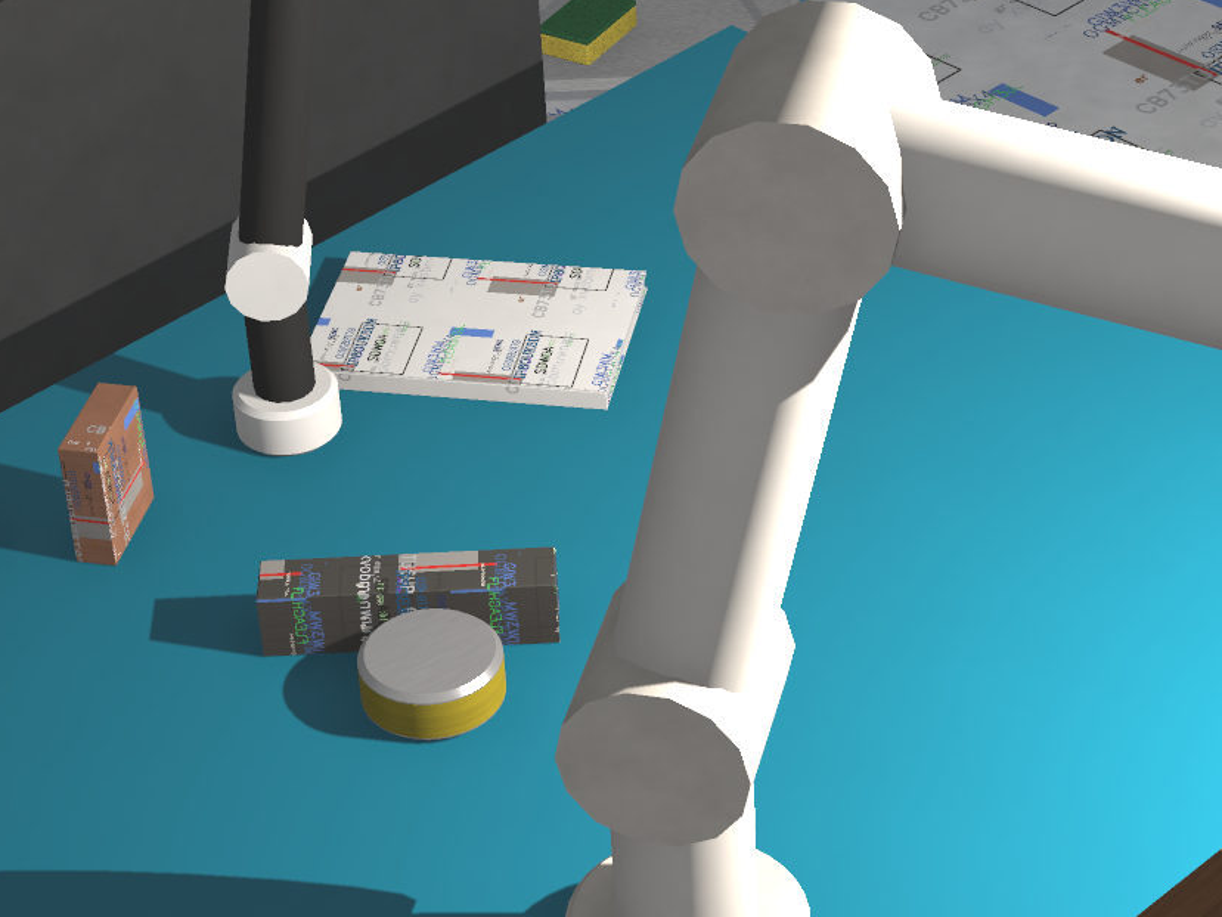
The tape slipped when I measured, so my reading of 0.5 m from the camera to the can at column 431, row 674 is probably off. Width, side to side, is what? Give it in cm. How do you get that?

Depth ≈ 193.8 cm
Endpoints: (359, 674), (504, 674)
Span in pixels = 504 − 359 = 145 px
Focal length ≈ 3370 px
True span = depth × span in pixels / focal length = 193.8 × 145 / 3370 = 8.3 cm
